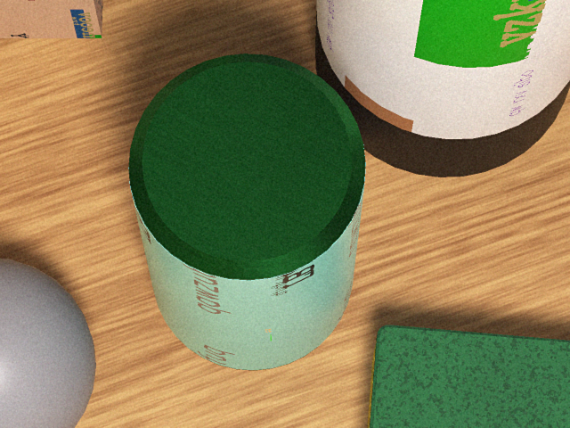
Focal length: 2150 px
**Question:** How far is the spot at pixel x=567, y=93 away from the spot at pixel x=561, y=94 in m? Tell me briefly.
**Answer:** Just about 0.026 m.

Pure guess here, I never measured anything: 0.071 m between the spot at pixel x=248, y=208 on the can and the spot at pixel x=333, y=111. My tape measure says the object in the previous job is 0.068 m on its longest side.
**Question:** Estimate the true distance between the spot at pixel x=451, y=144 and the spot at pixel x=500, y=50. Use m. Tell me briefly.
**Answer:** Somewhere around 0.083 m.

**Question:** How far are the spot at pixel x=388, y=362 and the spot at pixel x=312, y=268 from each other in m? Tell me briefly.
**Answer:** 0.075 m

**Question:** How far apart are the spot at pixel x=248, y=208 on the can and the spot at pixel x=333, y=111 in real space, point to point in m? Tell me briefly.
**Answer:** 0.037 m

